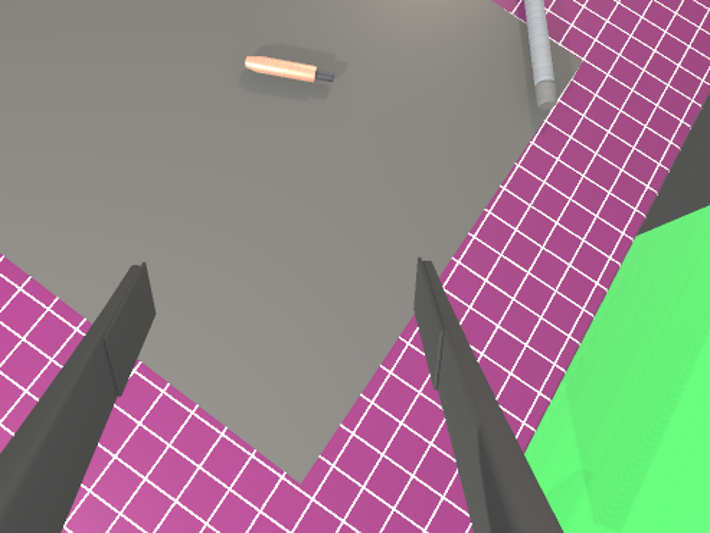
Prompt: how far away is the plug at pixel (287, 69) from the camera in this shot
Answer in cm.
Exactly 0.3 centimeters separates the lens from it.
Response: 0.3 centimeters can't be right. It looks like about 31.1 centimeters.

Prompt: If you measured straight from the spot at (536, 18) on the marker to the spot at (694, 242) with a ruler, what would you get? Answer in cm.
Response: about 69.6 centimeters

